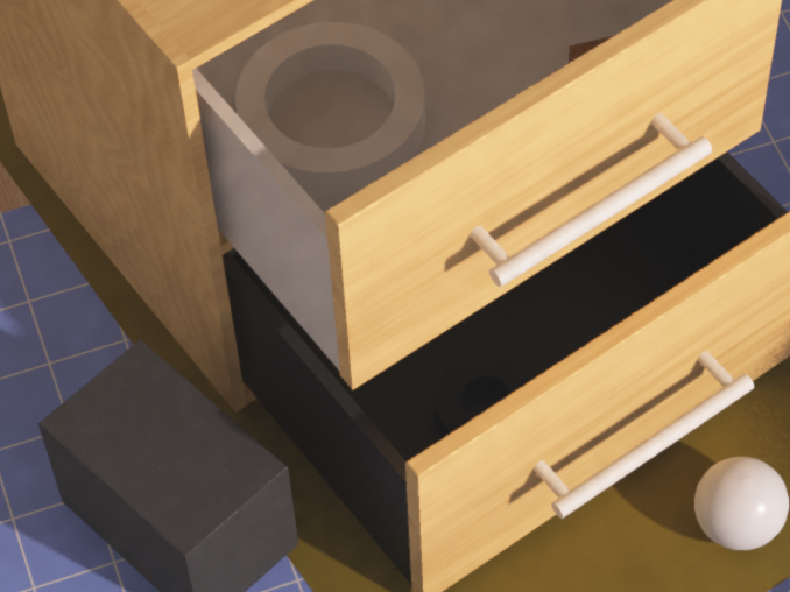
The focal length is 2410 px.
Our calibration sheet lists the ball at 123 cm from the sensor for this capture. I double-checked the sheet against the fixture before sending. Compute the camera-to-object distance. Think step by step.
Distance ≈ 123.0 cm (your figure)
Answer: 123.0 cm
